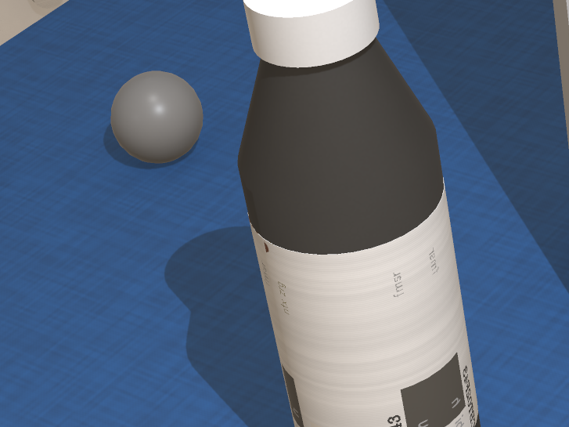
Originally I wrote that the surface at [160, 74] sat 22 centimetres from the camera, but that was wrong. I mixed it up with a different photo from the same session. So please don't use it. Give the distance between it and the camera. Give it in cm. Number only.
66.8
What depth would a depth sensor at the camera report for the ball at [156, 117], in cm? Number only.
65.9
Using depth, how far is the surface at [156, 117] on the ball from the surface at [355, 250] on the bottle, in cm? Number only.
20.6
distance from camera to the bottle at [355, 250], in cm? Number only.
46.5
